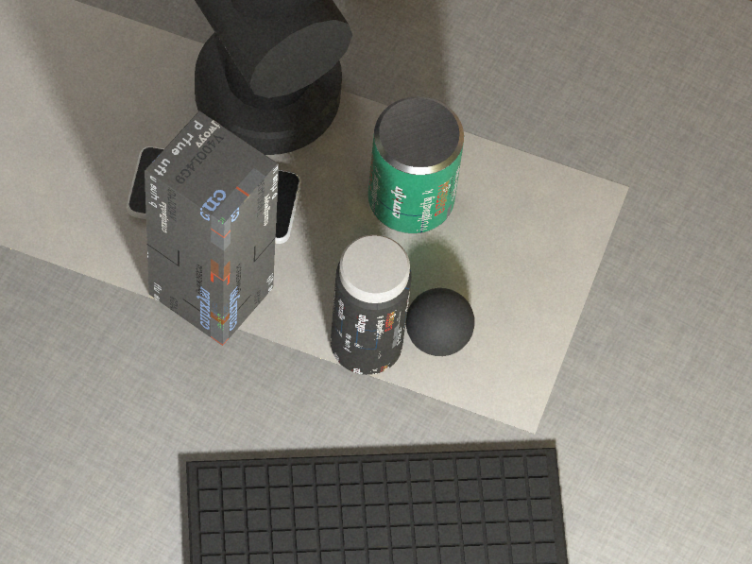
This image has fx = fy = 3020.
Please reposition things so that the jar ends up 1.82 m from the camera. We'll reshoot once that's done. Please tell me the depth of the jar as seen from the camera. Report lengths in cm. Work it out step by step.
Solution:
Physical size ≈ 5.9 cm
Edge pixels: (333, 300), (406, 309)
Apparent size = √((406 - 333)² + (309 - 300)²) = 74 px
Depth = focal length · physical size / apparent size = 3020 · 5.9 / 74 = 240.8 cm
